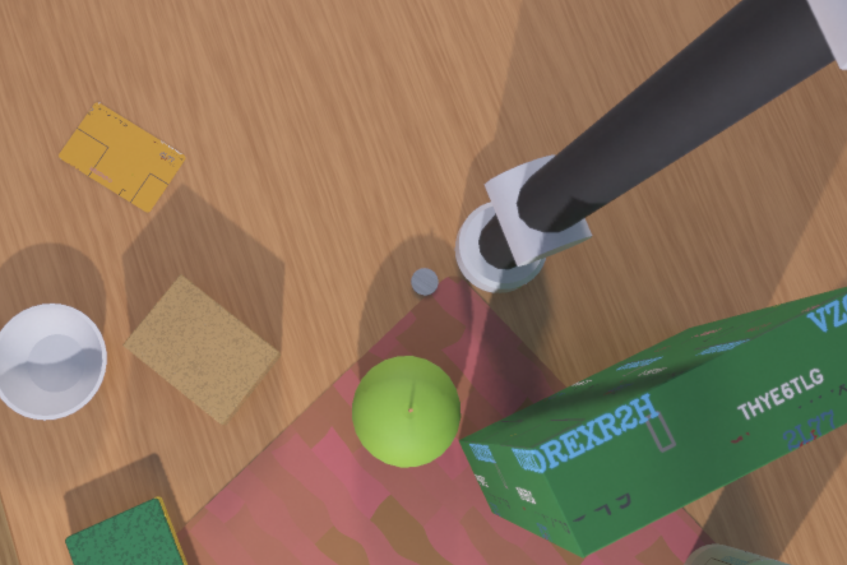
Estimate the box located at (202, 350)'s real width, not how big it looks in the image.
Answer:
6.5 centimetres
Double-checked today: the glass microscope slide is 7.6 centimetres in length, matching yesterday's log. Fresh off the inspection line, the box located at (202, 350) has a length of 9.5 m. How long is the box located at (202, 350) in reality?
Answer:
I think there's been a mix-up: it looks like 9.5 centimetres, not 9.5 m.
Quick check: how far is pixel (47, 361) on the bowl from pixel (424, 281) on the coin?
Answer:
29.3 centimetres
